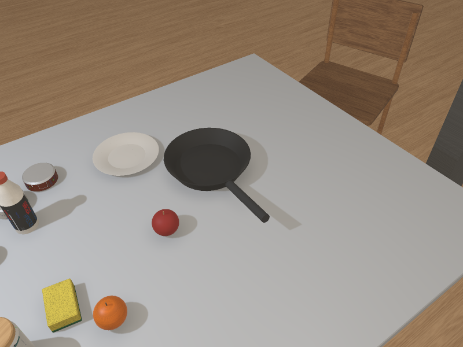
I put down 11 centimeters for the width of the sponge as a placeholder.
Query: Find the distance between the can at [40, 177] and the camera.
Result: approximately 106.7 centimeters
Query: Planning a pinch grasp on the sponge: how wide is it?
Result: approximately 6.4 centimeters
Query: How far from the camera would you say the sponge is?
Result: approximately 80.7 centimeters
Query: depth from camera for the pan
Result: approximately 114.2 centimeters
